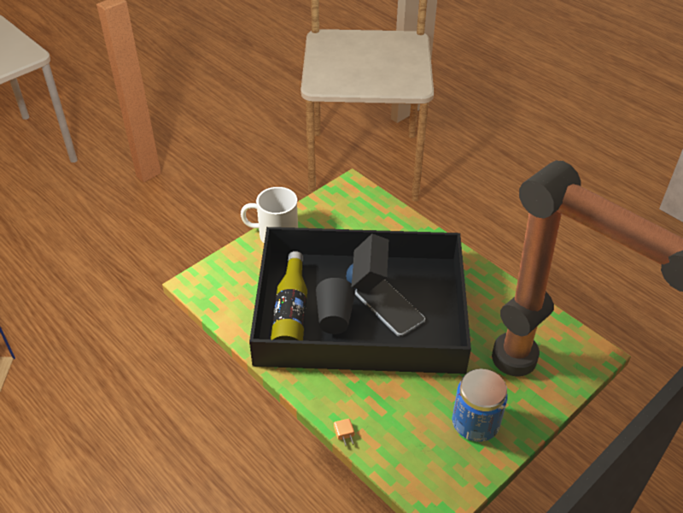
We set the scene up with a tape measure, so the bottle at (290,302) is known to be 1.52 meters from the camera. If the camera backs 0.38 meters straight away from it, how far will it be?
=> 1.9 meters.
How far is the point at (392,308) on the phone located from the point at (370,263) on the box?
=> Approximately 0.13 meters.
